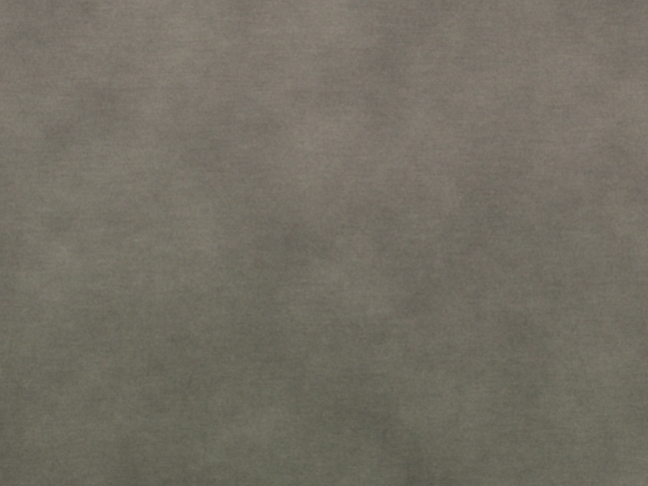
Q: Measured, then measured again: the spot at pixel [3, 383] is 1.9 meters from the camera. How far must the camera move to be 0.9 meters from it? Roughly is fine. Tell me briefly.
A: It works out to 1 meter.
